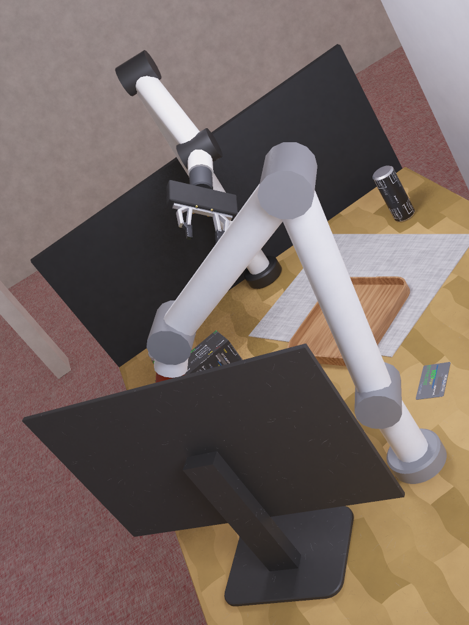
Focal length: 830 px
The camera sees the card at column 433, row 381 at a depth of 1.51 m.
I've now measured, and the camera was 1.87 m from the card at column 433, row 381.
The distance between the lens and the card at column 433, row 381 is 1.87 m.
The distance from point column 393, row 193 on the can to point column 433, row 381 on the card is 0.72 m.
